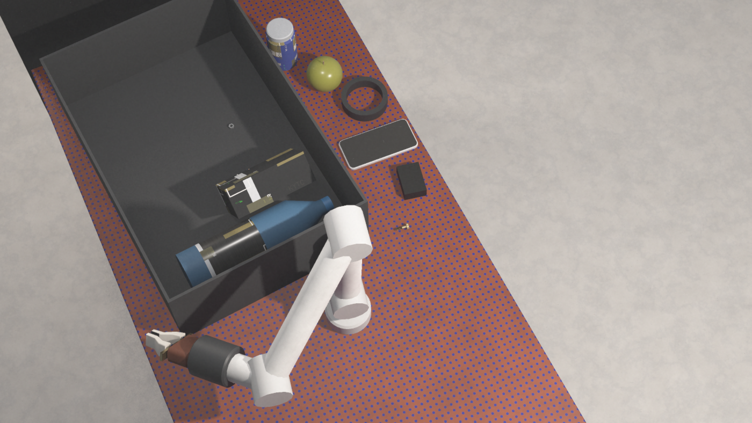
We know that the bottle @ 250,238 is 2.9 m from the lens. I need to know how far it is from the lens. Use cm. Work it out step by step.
Distance from the camera = 290.0 cm (as stated)
There's nothing to calculate: the depth is 290.0 cm.
